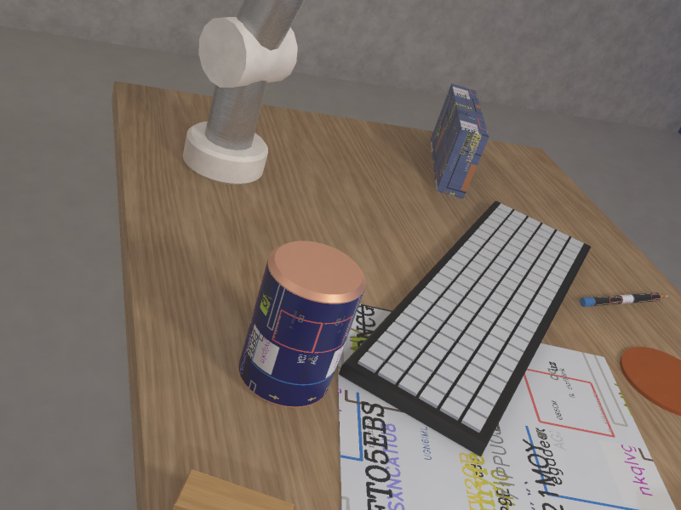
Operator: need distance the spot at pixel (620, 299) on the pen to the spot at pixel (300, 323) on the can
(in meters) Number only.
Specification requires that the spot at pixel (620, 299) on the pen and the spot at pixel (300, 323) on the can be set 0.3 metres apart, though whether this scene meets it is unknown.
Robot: 0.473
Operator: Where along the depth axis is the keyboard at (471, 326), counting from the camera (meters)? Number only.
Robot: 0.726
